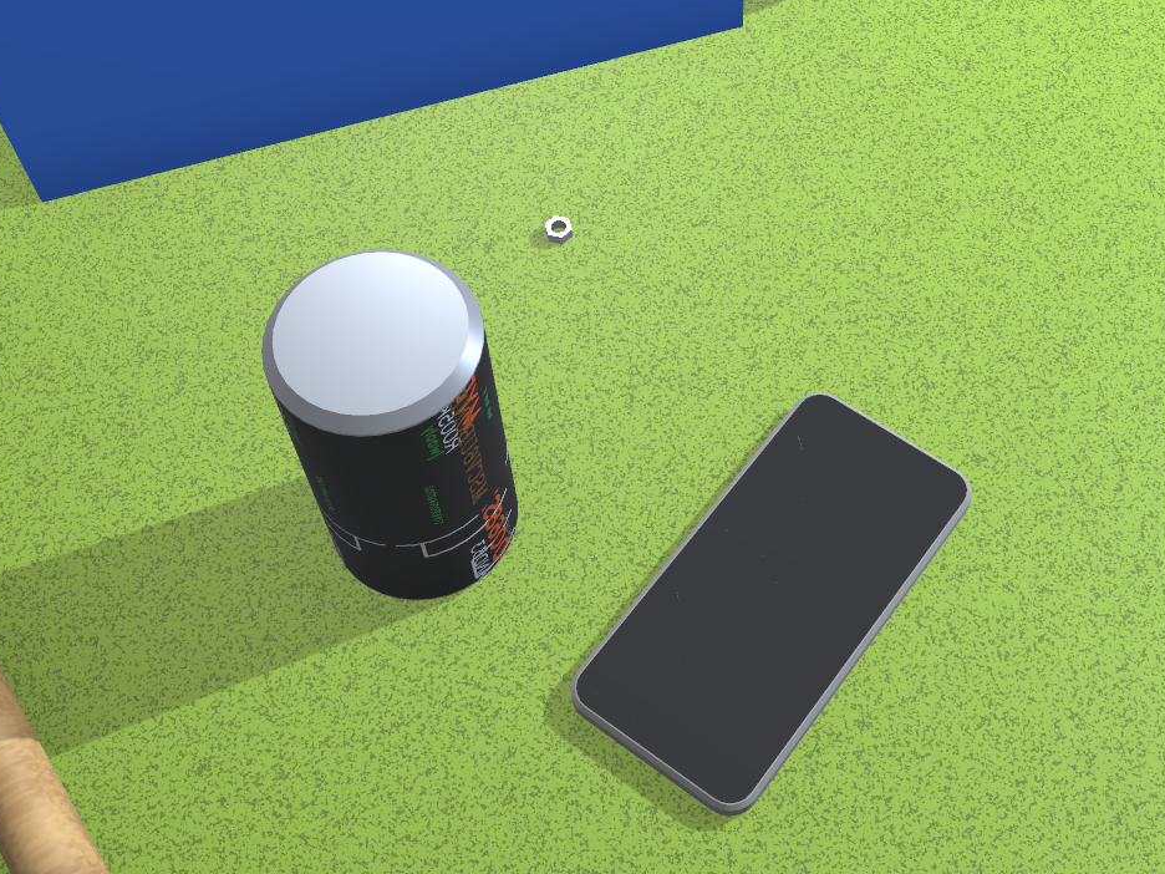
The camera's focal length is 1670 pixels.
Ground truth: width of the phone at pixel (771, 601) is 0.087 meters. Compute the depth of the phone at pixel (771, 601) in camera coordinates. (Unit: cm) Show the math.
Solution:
True size ≈ 8.7 cm (your figure)
Edges: (688, 534), (859, 659)
Size in the image = √((859 - 688)² + (659 - 534)²) = 212 px
Depth = focal length × true size / size in the image = 1670 × 8.7 / 212 = 68.5 cm
